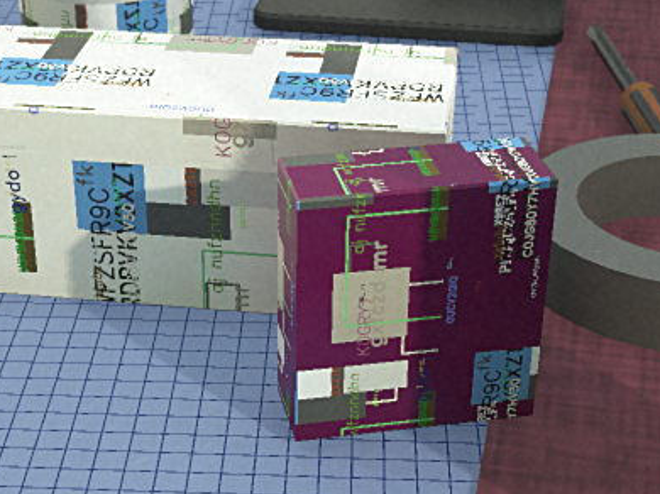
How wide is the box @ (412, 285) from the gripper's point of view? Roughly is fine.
7 centimetres.
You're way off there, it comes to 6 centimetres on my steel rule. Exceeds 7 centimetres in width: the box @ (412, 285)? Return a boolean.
False
